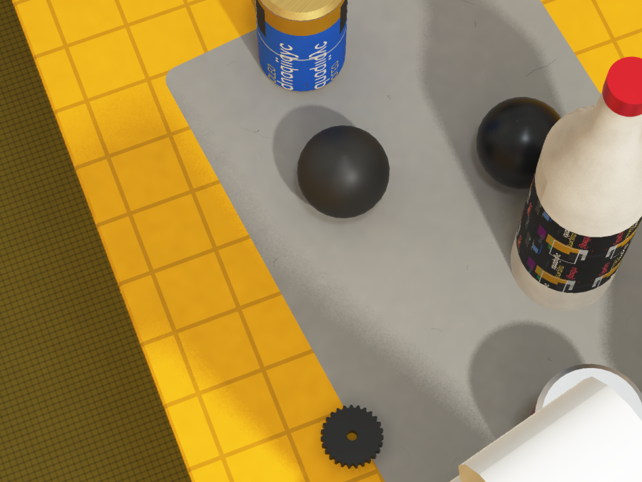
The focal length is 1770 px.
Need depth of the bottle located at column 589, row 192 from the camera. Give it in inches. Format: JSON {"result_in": 42.9}
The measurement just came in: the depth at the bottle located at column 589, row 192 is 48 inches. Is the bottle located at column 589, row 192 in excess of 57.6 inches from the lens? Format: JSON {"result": false}
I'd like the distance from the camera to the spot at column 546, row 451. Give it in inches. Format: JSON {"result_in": 34.1}
